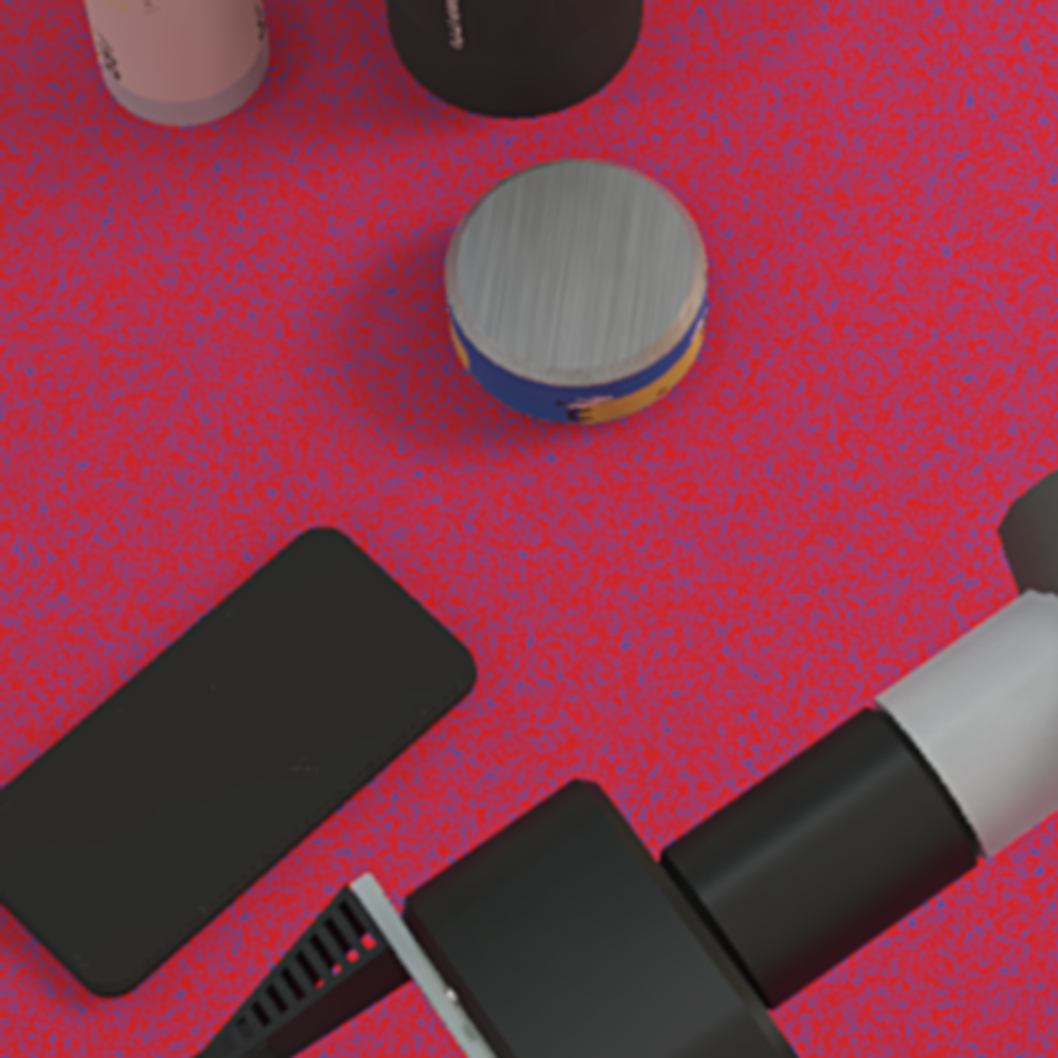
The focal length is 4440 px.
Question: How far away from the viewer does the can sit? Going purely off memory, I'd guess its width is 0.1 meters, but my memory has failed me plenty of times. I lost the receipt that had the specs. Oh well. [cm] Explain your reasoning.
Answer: Physical span: about 8.3 cm
Opposite edges: (448, 291), (705, 291)
Apparent span = 705 - 448 = 257 px
Depth = focal length * physical span / apparent span = 4440 * 8.3 / 257 = 143.4 cm
